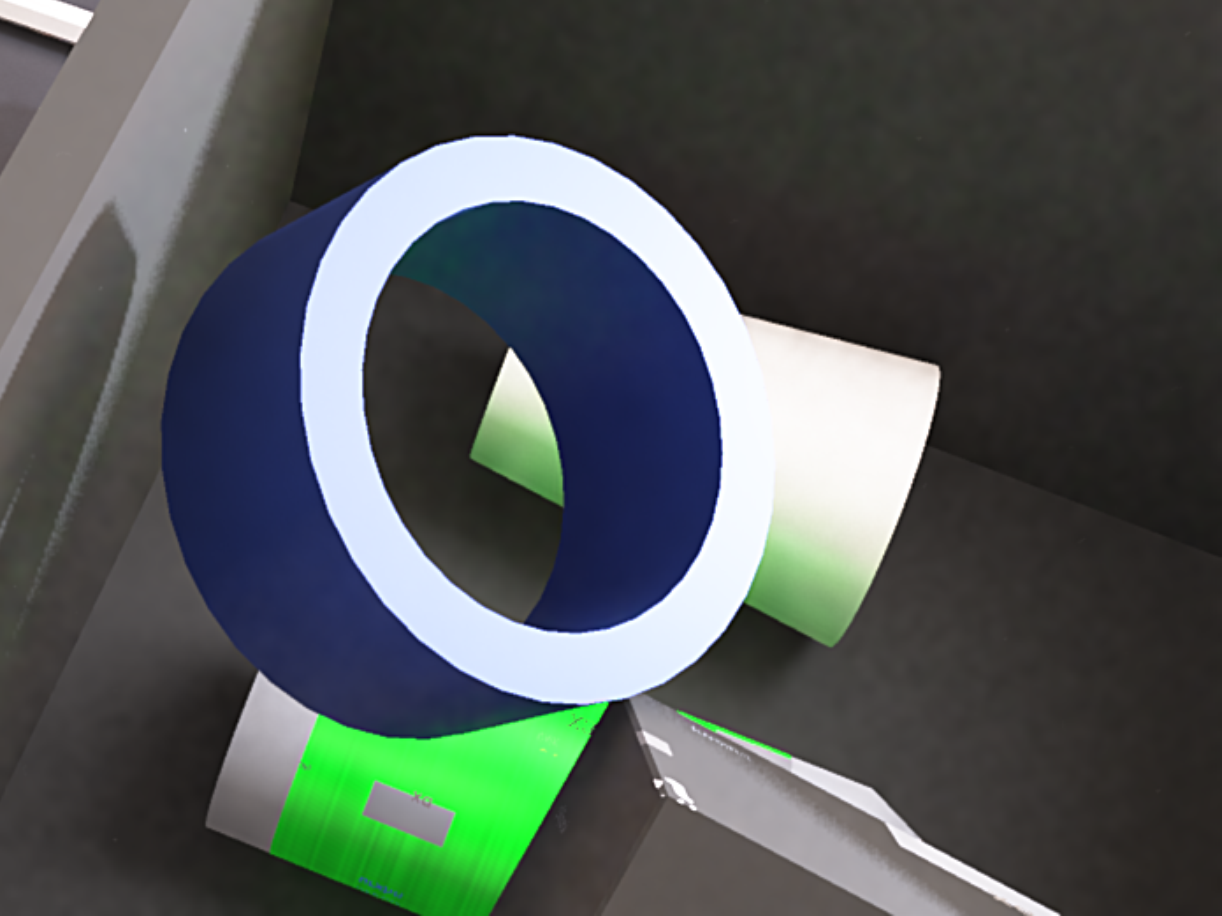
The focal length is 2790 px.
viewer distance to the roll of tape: 0.52 m
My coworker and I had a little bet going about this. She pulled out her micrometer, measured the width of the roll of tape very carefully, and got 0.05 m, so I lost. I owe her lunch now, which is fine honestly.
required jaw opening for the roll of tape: 0.05 m
